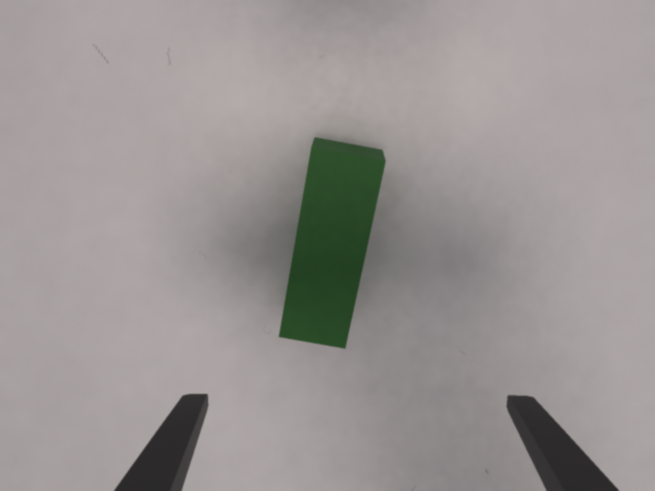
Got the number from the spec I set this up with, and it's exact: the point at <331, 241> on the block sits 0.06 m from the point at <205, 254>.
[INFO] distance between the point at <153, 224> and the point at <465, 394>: 0.16 m
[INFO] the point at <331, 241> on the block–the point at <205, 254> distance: 0.06 m
